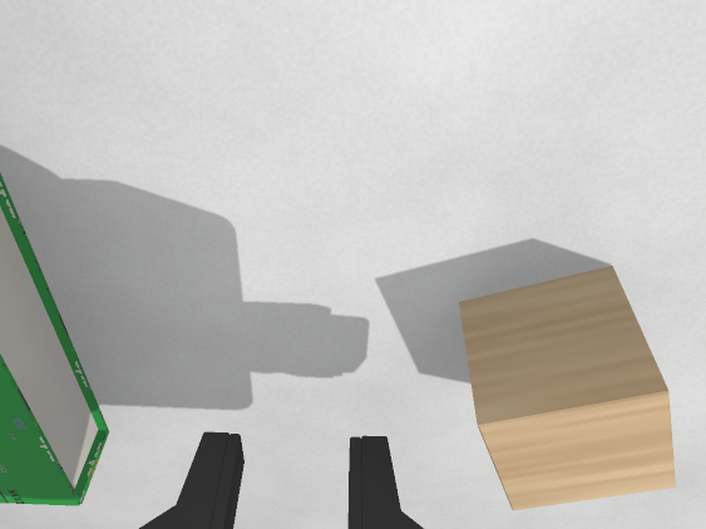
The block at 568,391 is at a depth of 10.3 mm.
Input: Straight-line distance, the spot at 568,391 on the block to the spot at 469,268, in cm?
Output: 3 centimetres.
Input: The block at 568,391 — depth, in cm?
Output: That 10.3 mm doesn't fit this picture. I'd estimate 10.3 centimetres.
